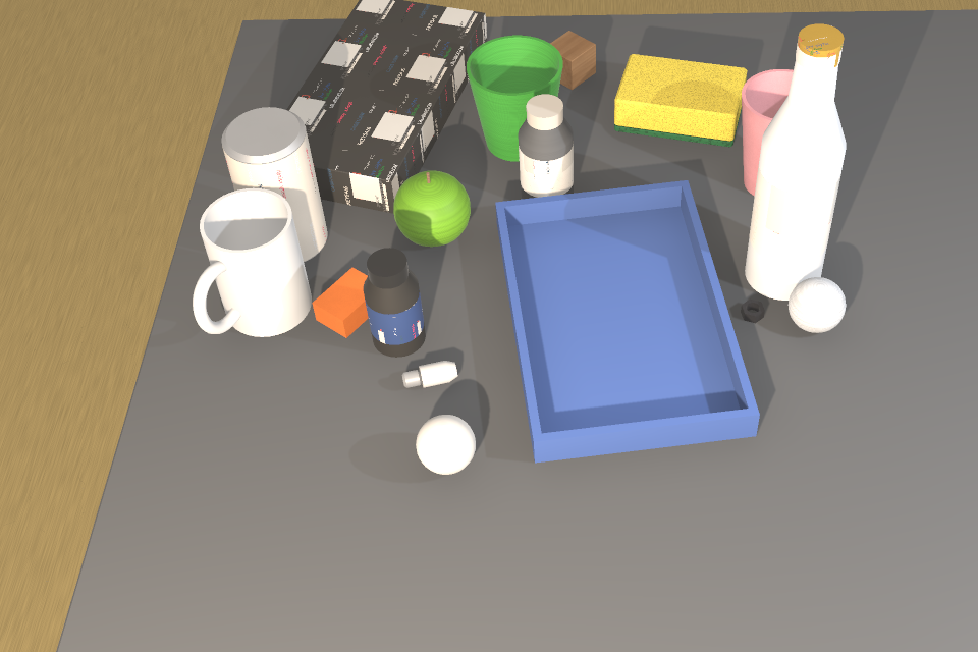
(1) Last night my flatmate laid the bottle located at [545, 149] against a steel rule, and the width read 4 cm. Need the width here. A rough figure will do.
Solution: 4 cm
